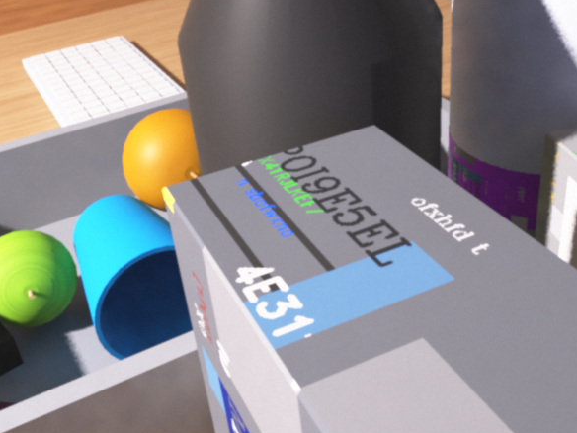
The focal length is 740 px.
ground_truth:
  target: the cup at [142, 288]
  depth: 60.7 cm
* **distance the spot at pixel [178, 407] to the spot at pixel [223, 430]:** 18.7 cm
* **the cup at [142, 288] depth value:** 60.7 cm
